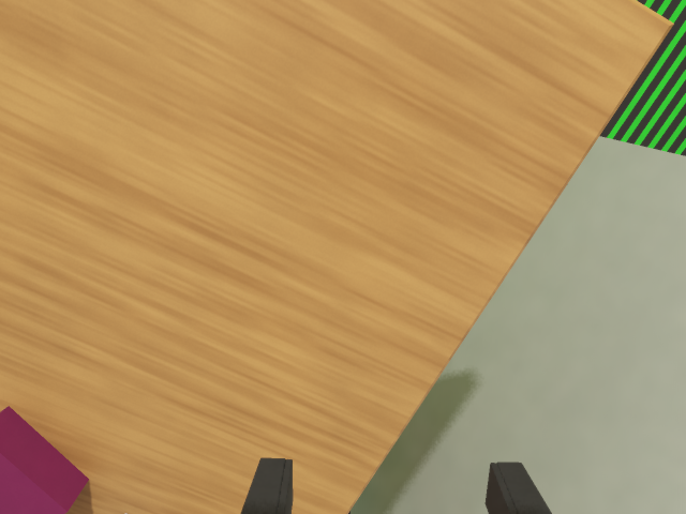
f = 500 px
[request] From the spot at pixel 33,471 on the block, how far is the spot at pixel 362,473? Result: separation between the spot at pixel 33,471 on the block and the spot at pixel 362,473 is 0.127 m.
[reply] The straight-line distance between the spot at pixel 33,471 on the block and the spot at pixel 362,473 is 0.127 m.
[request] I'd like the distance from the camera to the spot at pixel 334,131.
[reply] The camera is separated from the spot at pixel 334,131 by 0.161 m.
